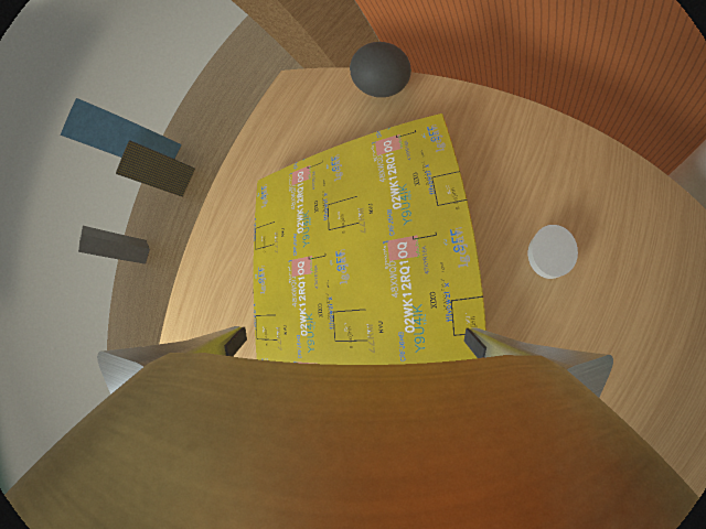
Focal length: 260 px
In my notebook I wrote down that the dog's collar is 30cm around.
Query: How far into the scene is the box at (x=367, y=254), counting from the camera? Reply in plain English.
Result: The z-distance from the camera to the box at (x=367, y=254) is 21.5cm.
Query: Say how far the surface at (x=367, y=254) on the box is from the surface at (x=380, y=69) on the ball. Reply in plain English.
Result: Taking depth into account, the surface at (x=367, y=254) on the box and the surface at (x=380, y=69) on the ball are 18.1cm apart.
